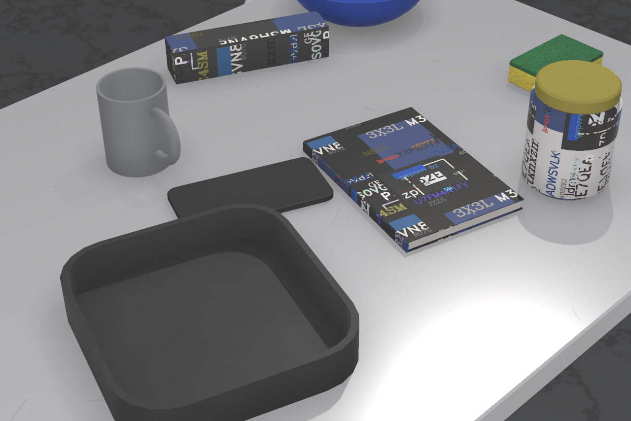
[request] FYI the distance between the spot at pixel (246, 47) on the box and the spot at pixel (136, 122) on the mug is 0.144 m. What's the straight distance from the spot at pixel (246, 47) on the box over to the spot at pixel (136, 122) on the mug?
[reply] 0.144 m.
